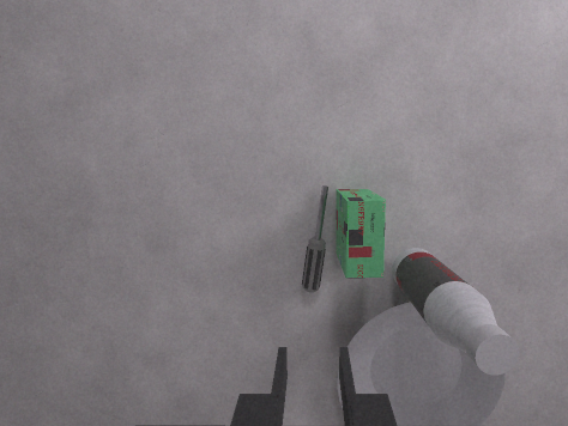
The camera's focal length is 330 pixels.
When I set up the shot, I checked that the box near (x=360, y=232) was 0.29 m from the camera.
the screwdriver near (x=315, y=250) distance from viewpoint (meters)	0.35
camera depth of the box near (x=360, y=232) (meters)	0.29
